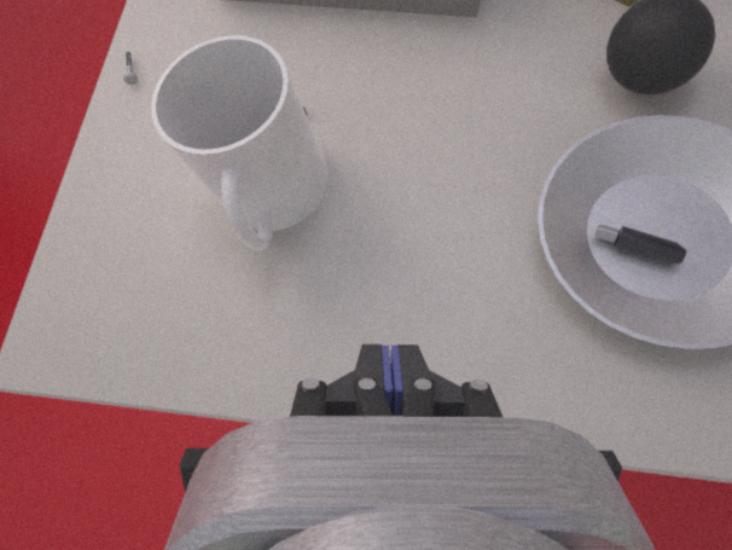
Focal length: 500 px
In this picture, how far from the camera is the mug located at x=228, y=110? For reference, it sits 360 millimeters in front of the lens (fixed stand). 360 millimeters
